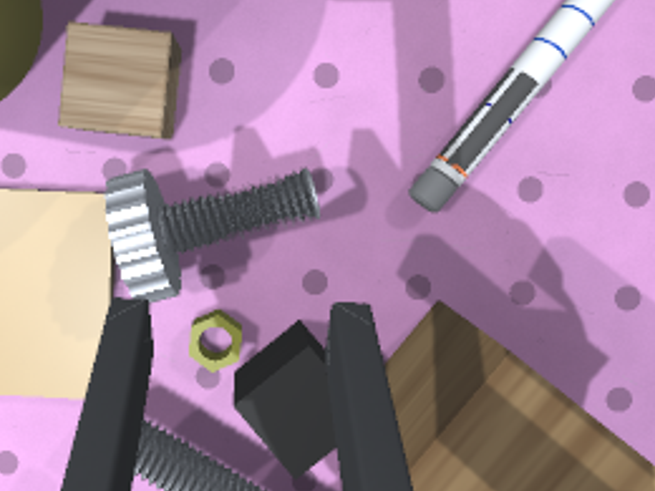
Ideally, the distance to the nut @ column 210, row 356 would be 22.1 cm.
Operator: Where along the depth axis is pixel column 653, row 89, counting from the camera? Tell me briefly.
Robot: 20.4 cm from the camera.
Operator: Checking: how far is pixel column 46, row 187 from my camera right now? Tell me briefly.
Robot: It's 18 cm away.
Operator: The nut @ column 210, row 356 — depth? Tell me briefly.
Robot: The camera is 19.1 cm from the nut @ column 210, row 356.
